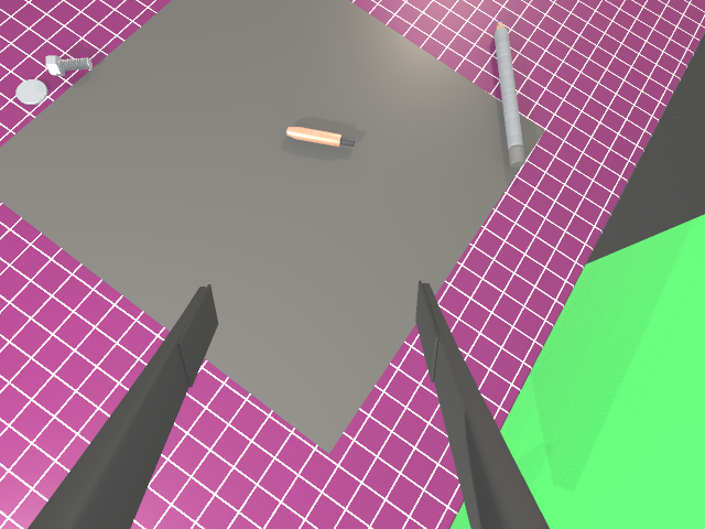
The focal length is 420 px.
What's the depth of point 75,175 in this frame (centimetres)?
About 30 centimeters from the camera.
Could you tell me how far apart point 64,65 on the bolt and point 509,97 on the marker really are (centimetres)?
Estimated: 34 centimeters.
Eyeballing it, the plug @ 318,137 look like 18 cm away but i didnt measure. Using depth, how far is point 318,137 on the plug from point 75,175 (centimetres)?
Around 17.5 centimeters.
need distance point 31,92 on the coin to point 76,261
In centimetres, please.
About 13.8 centimeters apart.
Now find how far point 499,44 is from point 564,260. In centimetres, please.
Roughly 19 centimeters.
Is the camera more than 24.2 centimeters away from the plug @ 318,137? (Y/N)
Y
